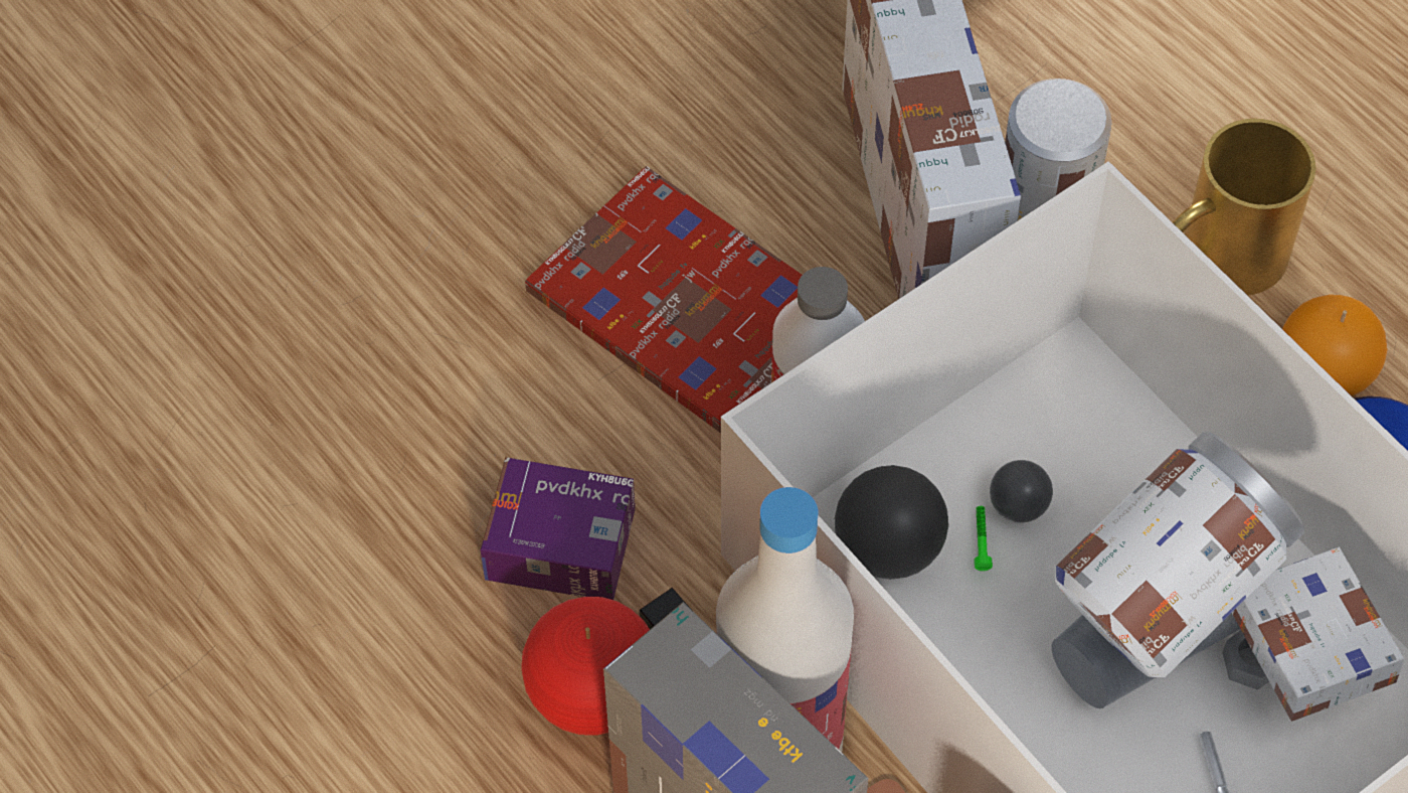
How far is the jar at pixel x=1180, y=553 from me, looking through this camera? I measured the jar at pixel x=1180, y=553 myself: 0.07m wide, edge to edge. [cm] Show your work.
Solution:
Real span = 7.0 cm (given)
Edges: (1127, 497), (1234, 608)
Span in the image = sqrt((1234 - 1127)^2 + (608 - 497)^2) = 154 px
Focal length: about 2850 px
Depth = focal length * real span / span in the image = 2850 * 7.0 / 154 = 129.5 cm
